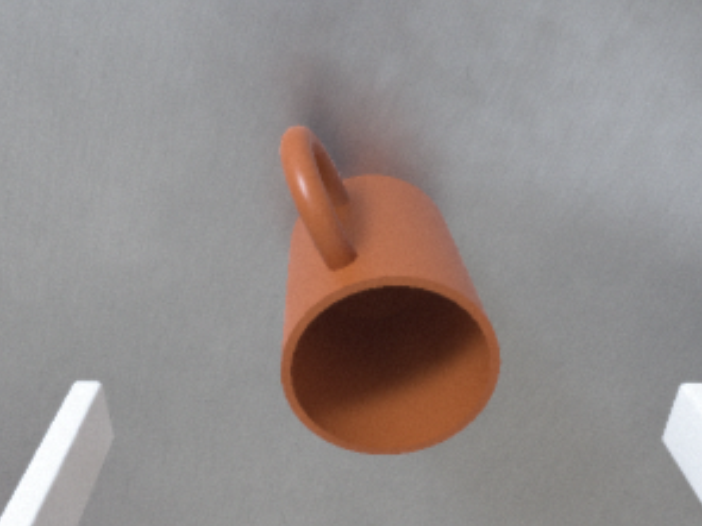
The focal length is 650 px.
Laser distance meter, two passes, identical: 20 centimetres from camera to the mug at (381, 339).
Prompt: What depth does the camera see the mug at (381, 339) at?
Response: 20 centimetres

